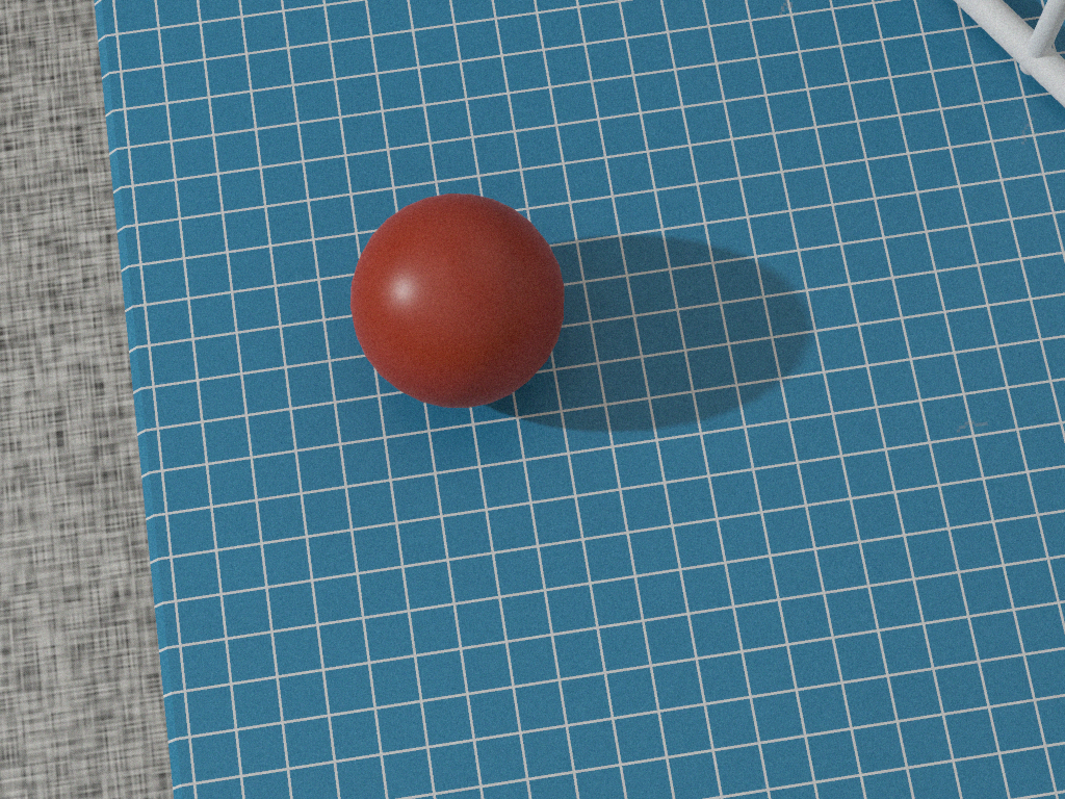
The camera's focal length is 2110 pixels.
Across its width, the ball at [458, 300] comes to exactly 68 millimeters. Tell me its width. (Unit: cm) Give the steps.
Actual span = 6.8 cm (given)
So the width is 6.8 cm.
